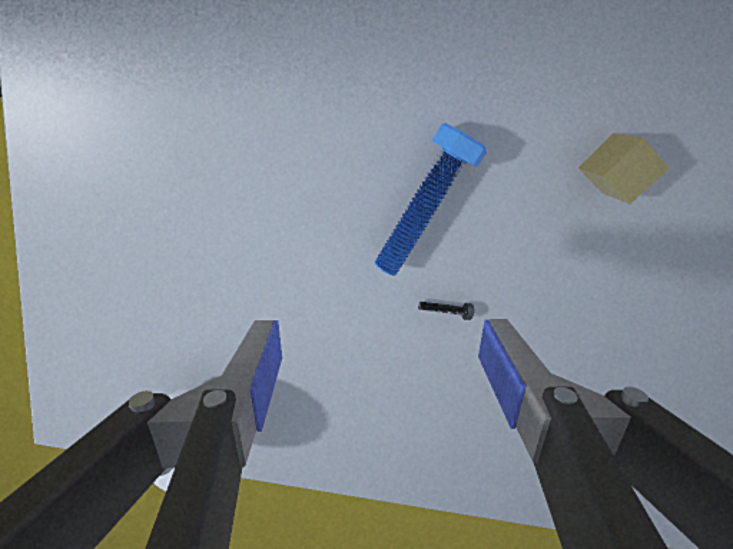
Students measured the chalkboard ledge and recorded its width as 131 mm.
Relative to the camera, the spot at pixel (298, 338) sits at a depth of 258 mm.
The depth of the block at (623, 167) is 191 mm.
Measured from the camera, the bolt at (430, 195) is 201 mm away.
